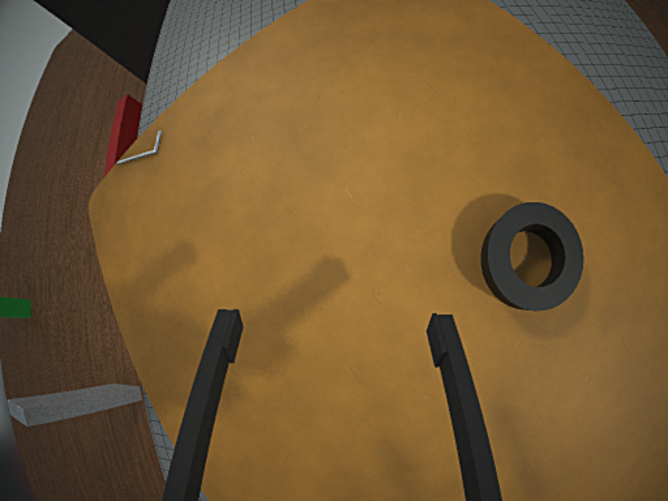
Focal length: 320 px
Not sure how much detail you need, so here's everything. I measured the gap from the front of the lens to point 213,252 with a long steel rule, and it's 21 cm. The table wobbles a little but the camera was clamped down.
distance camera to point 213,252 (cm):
21
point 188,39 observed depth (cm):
27
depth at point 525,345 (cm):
15
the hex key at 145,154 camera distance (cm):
25
